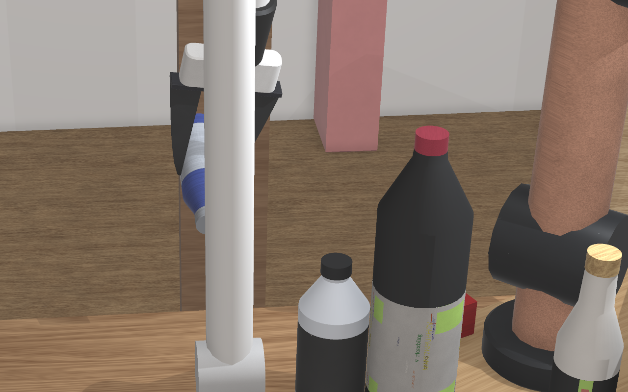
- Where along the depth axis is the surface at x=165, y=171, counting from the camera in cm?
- 371.5cm or so.
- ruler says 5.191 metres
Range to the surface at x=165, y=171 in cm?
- It's 519.1cm away.
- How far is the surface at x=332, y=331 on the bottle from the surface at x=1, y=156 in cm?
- 376.1cm
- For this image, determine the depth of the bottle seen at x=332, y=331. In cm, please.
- It's 173.7cm away.
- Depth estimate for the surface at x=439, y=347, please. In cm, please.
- That's 170.8cm.
